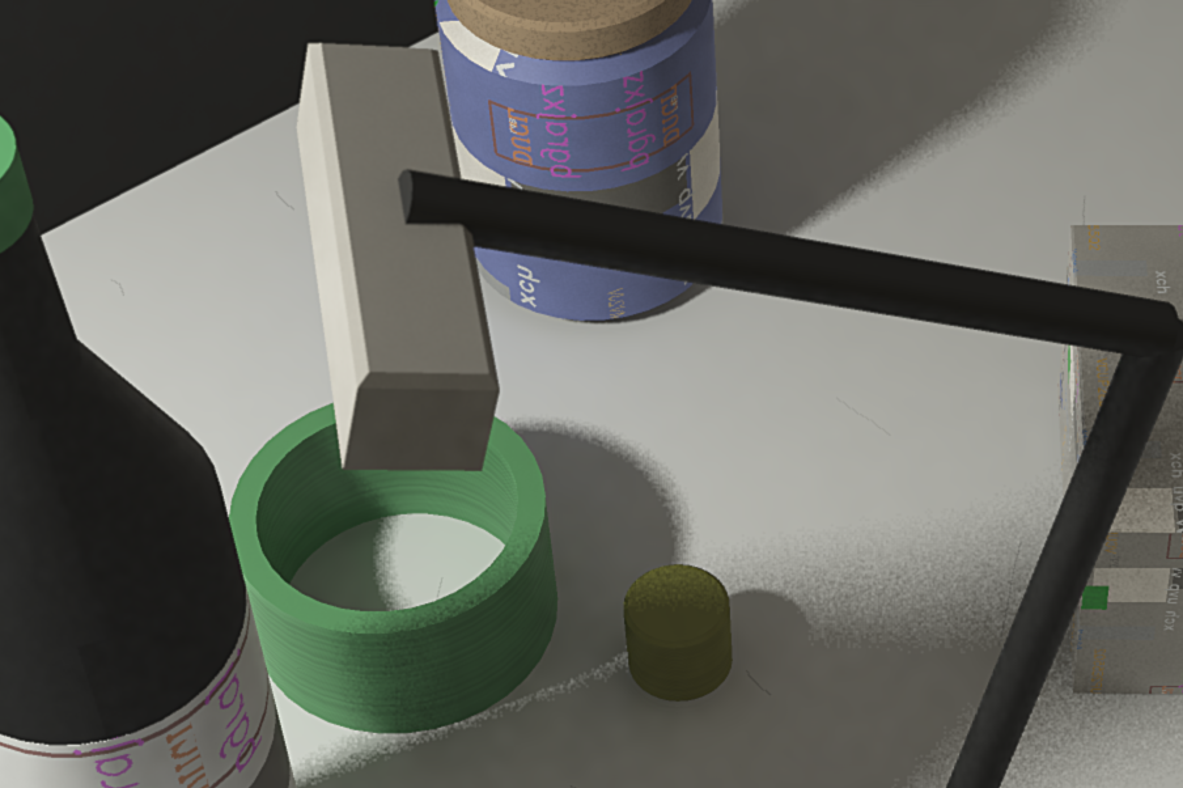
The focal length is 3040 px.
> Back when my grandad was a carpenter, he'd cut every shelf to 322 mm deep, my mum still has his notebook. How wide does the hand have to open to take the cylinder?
30 mm
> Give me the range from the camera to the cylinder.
875 mm
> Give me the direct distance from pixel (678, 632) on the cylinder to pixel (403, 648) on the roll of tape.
79 mm
